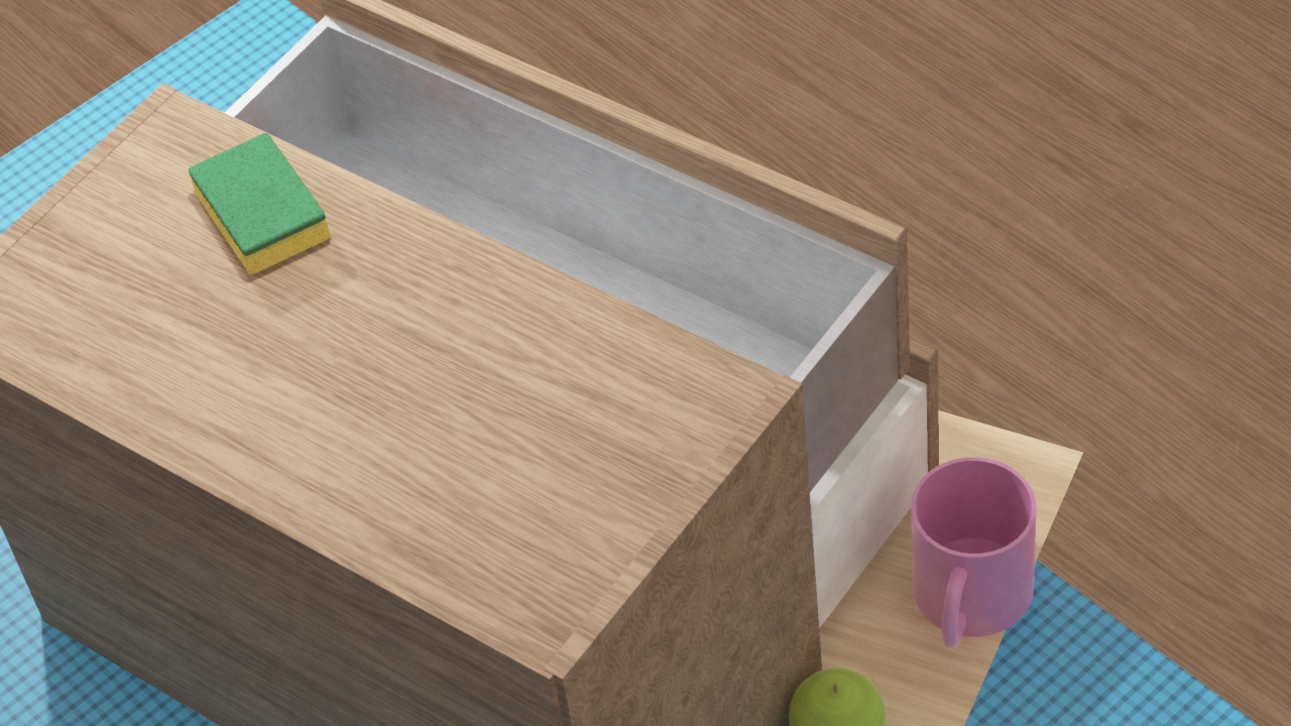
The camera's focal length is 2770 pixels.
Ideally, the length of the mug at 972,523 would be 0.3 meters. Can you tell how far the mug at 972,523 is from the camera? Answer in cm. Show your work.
Actual size ≈ 12.2 cm
Opposite edges: (972, 457), (976, 636)
Size in the image = √((976 − 972)² + (636 − 457)²) = 179 px
Depth = focal length × actual size / size in the image = 2770 × 12.2 / 179 = 188.8 cm
